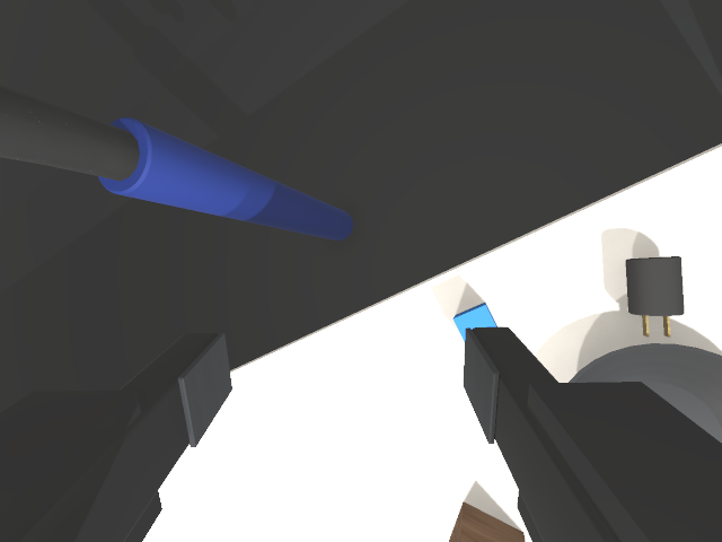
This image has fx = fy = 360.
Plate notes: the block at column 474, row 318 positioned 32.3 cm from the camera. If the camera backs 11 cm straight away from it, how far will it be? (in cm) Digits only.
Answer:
43.3
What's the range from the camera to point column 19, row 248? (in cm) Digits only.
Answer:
170.6
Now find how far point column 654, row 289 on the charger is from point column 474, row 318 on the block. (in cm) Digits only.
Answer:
13.7
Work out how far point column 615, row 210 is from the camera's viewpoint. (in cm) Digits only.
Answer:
31.6
